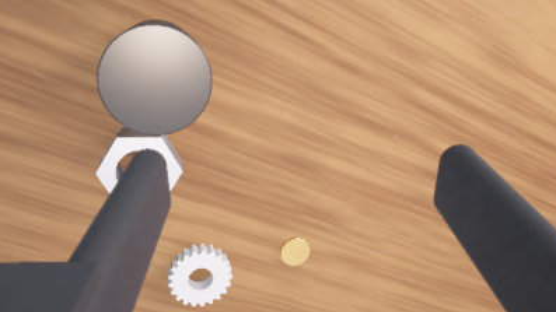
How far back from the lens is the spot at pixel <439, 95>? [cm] 28.1 cm
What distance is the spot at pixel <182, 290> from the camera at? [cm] 26.9 cm
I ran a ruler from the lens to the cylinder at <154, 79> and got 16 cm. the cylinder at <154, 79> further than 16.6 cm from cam no
